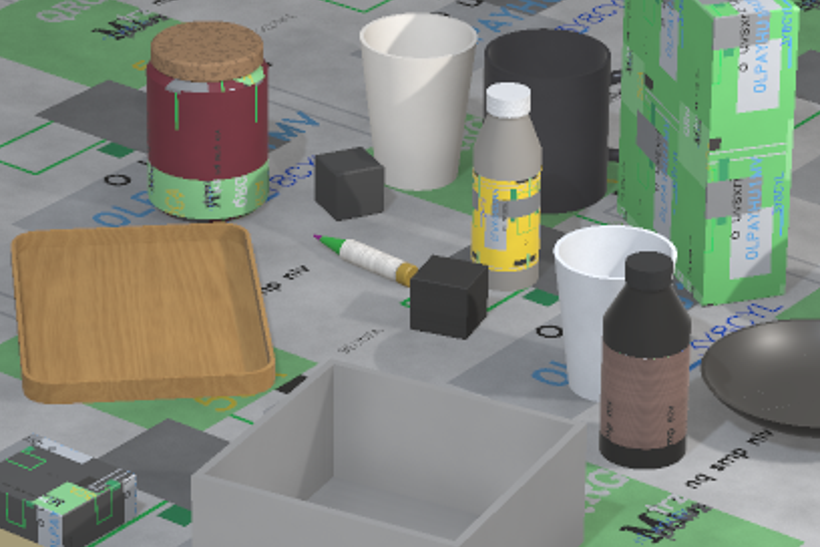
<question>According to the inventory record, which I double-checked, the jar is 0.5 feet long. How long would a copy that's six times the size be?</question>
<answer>3 feet</answer>
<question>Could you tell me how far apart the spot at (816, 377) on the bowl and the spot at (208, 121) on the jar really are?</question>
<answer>1.7 feet</answer>
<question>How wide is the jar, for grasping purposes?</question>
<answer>0.3 feet</answer>
